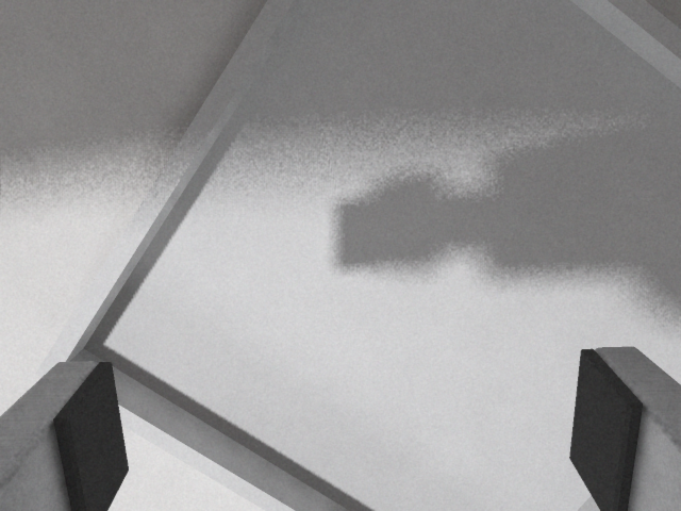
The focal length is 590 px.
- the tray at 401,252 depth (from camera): 18.9 cm.
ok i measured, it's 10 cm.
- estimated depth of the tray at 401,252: 10 cm.
